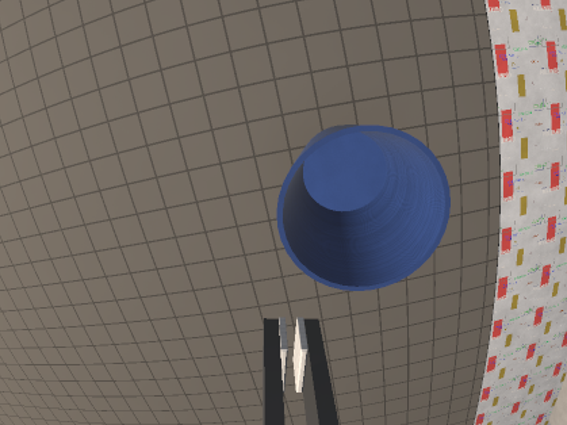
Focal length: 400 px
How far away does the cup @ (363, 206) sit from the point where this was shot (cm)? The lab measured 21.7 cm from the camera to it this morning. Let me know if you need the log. 21.7 cm.
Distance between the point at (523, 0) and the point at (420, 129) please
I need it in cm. Approximately 67.1 cm.
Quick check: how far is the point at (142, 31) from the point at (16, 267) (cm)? Approximately 18.6 cm.
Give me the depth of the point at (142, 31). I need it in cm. Approximately 18.3 cm.
